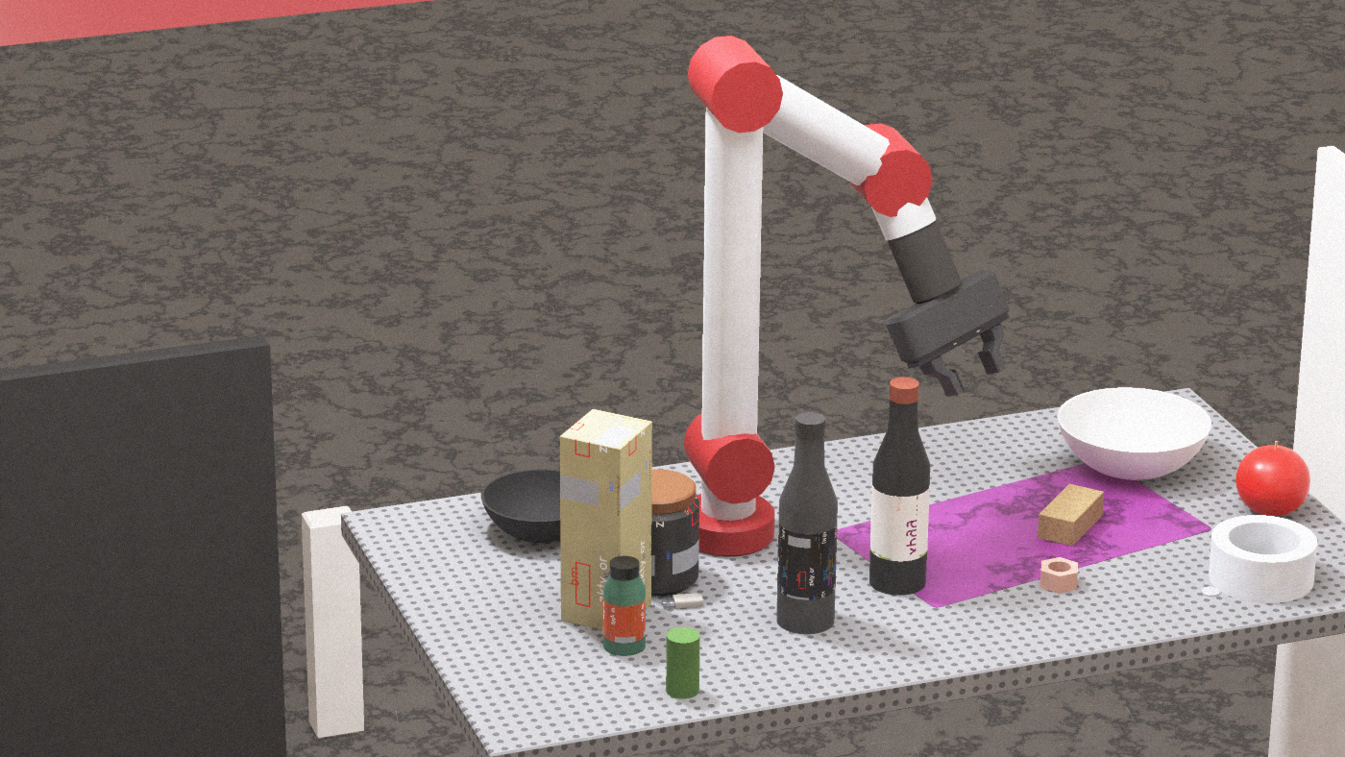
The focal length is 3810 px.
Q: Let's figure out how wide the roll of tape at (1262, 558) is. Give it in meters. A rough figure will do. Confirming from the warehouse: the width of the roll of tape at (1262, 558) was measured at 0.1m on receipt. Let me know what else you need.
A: 0.1m.
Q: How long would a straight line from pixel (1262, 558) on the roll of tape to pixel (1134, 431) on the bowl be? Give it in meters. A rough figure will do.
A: 0.4m.
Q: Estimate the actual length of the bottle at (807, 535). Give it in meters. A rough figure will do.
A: 0.2m.
